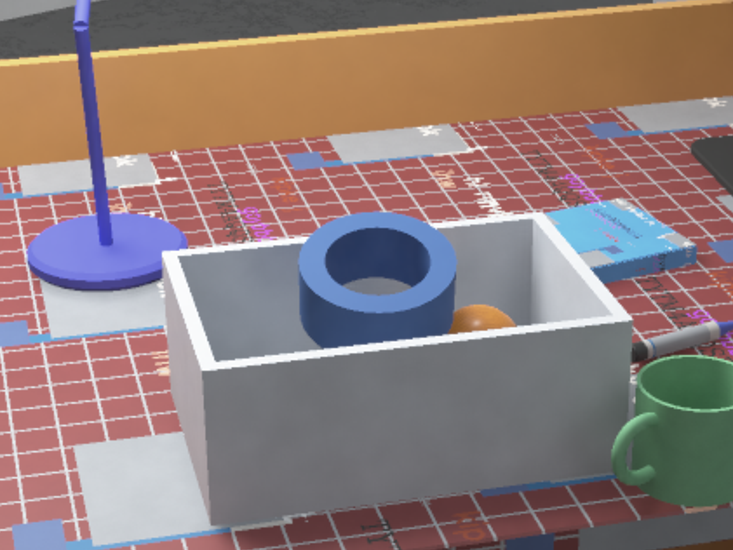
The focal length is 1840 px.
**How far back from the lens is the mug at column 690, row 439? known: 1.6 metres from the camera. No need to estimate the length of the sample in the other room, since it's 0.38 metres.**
That's 1.6 metres.

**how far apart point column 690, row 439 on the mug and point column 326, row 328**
Straight line: 0.34 metres.

